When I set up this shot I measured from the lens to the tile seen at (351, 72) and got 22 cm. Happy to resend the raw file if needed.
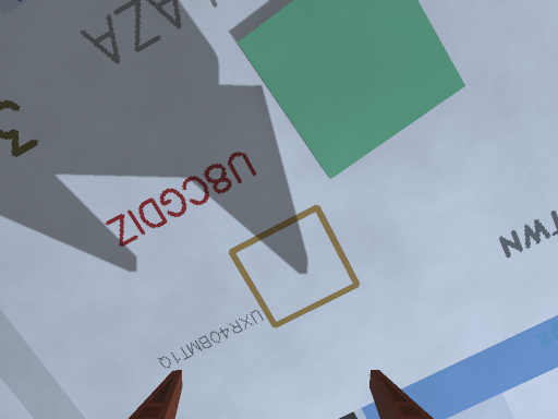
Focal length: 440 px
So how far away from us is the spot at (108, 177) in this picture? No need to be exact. That's 24 cm.
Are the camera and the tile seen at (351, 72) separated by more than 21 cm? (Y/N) Y.
